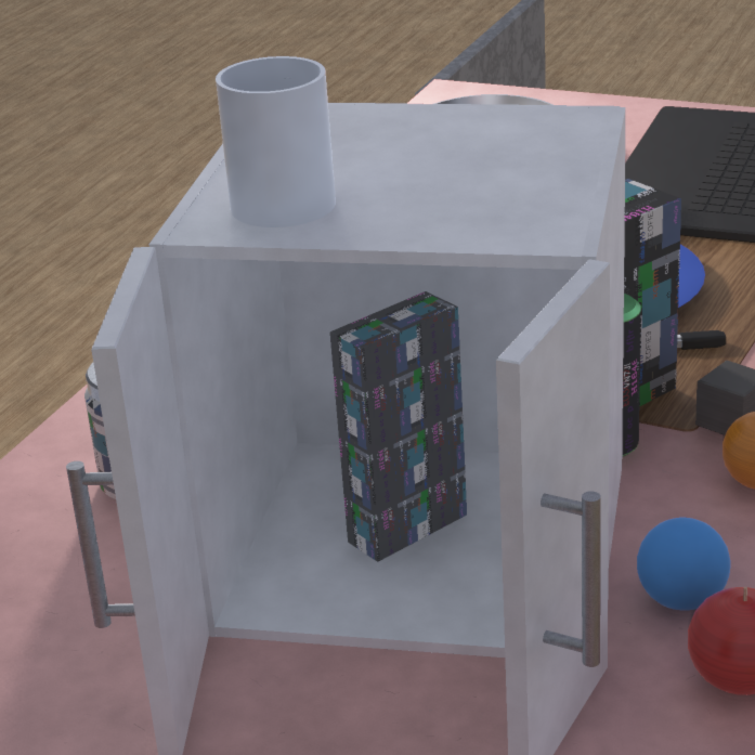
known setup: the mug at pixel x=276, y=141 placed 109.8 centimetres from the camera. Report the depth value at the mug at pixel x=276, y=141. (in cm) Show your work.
Distance from the camera: about 109.8 cm (as stated)
There's nothing to calculate: the depth is 109.8 cm.
